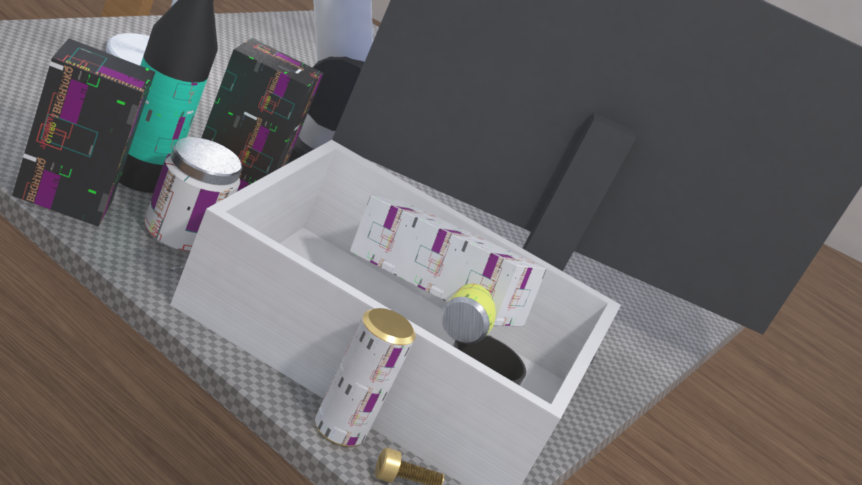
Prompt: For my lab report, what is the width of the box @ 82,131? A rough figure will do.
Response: About 4 inches.

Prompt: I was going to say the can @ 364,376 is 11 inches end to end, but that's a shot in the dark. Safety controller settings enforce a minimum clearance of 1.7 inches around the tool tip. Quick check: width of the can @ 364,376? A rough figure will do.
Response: About 2 inches.

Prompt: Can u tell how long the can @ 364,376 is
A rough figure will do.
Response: About 6 inches.

